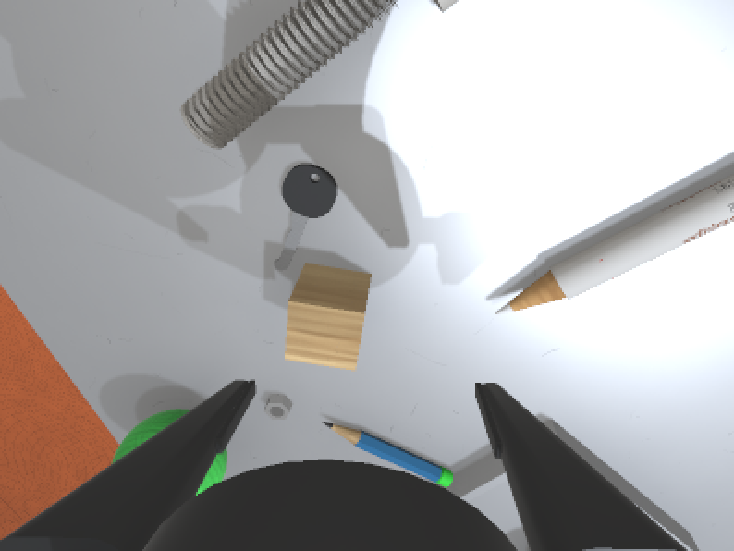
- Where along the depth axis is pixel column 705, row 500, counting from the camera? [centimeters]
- Around 26.9cm.
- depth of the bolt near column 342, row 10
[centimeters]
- Around 13cm.
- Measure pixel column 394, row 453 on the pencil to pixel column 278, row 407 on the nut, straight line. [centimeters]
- Around 7.2cm.
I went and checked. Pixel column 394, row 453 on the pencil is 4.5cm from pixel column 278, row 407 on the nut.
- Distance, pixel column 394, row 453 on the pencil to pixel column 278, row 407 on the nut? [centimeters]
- 4.5cm.
